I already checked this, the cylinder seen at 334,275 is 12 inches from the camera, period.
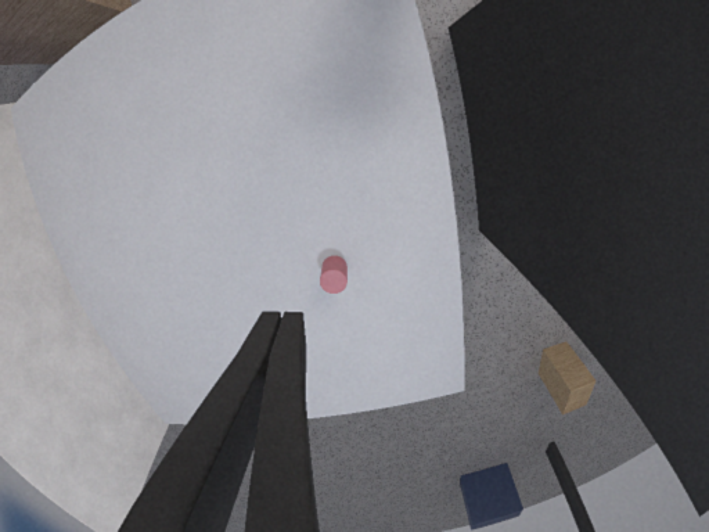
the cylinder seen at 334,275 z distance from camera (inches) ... 12
